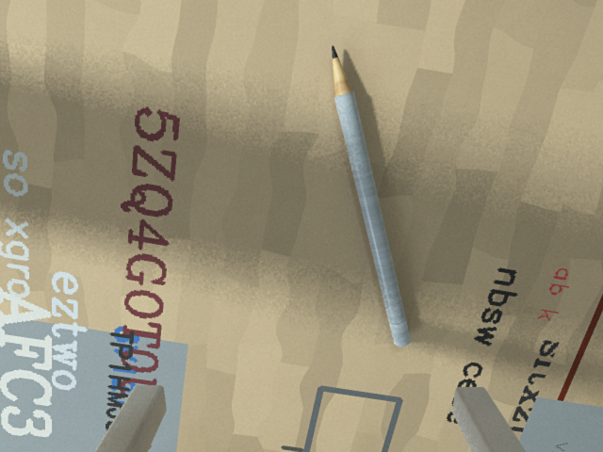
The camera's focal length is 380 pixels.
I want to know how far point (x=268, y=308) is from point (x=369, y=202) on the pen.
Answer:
72 mm.
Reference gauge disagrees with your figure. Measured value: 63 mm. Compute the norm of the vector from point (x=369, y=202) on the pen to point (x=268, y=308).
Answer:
63 mm.
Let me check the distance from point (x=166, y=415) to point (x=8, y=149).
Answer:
133 mm.
